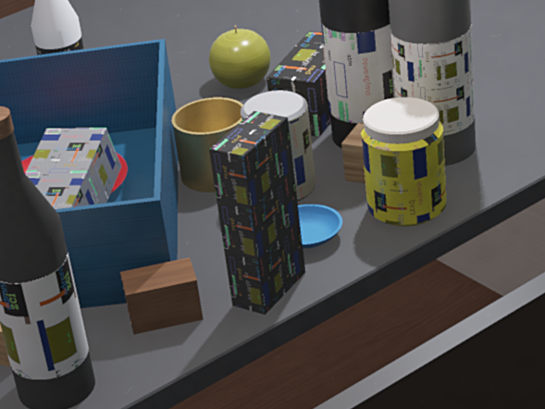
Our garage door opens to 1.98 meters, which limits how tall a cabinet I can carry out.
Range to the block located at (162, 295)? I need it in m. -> 1.41 meters
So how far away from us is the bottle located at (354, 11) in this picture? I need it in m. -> 1.59 meters
